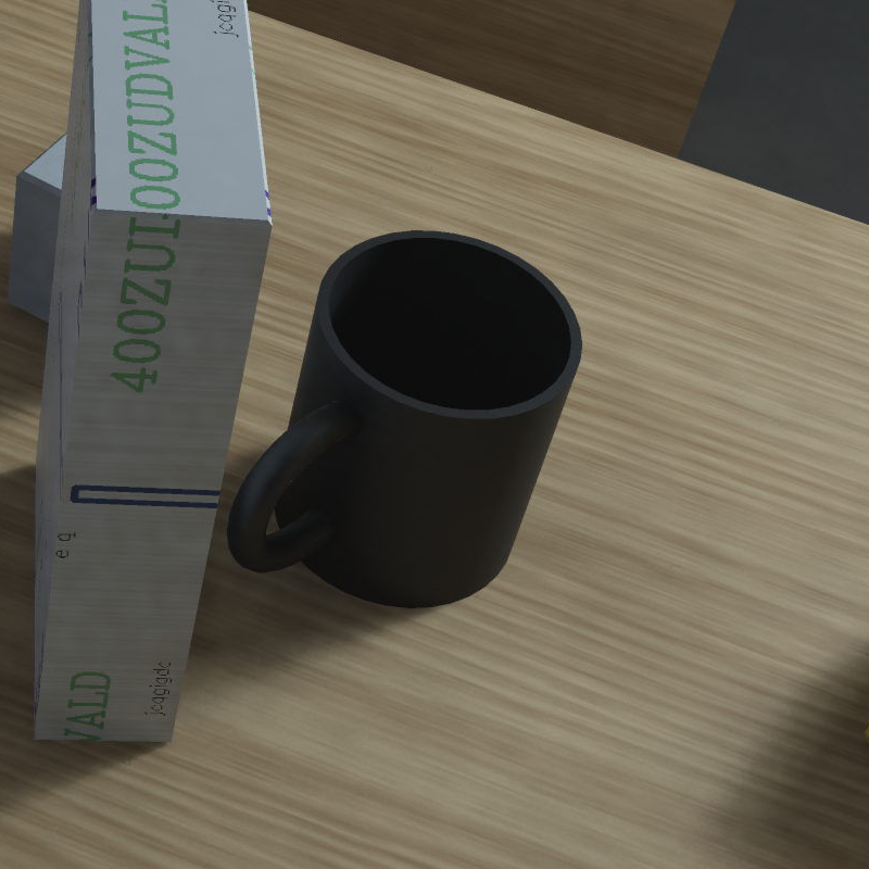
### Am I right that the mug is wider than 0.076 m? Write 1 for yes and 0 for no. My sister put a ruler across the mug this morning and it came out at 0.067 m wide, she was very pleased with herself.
0.

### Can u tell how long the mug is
It's 0.102 m long.

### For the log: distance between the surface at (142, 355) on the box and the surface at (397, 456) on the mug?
It comes to 0.119 m.

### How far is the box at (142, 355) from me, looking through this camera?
0.403 m from the camera.

